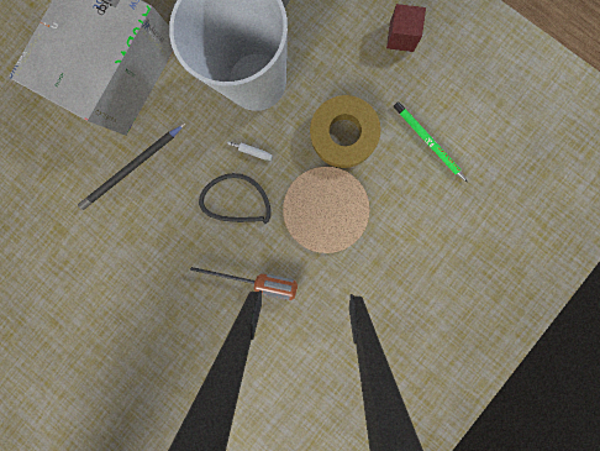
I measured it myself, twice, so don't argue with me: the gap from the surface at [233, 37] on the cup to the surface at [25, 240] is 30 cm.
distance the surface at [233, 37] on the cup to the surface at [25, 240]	30 cm
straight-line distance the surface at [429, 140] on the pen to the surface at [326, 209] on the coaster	12.3 cm
